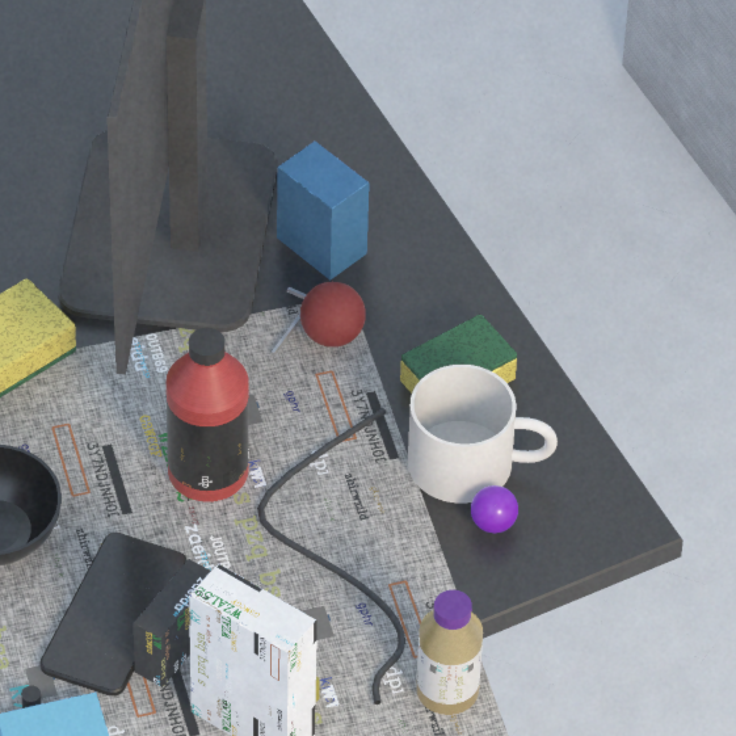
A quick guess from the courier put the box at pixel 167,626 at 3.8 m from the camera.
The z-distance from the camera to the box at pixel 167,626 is 3.5 m.
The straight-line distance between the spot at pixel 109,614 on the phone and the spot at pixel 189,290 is 0.4 m.
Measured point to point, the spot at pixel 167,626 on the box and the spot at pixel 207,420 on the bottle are 0.2 m apart.
